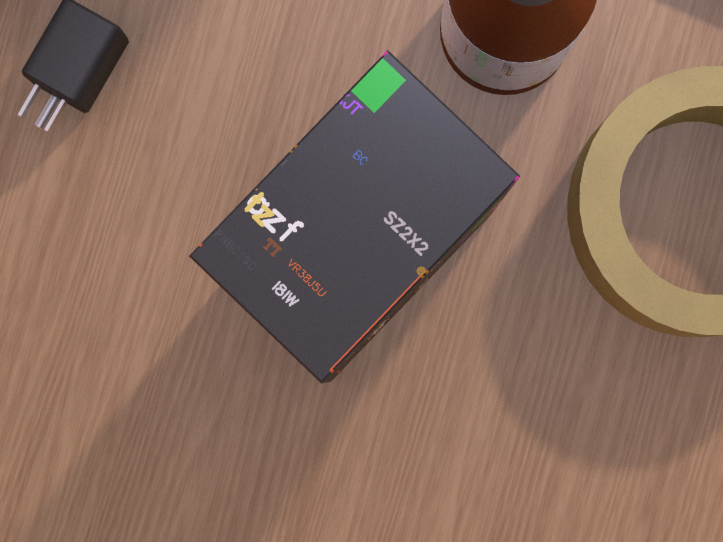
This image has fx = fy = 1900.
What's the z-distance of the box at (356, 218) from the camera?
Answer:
~0.65 meters.
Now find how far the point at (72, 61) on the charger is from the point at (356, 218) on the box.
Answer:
~0.19 meters.
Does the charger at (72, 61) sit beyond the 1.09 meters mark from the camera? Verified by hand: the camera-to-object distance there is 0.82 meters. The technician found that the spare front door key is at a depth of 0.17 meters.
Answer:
No.
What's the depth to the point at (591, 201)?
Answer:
~0.8 meters.
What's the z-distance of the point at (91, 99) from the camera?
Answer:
~0.84 meters.
